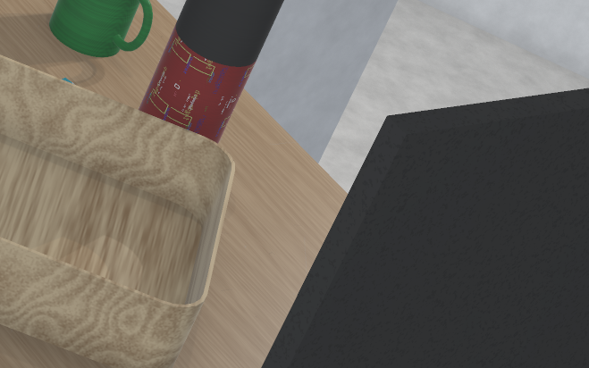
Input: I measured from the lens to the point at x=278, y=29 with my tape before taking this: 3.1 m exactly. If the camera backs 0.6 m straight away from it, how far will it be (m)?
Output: 3.7 m
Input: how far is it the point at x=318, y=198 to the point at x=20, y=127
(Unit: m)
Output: 0.28 m
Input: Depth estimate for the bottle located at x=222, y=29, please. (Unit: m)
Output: 2.01 m
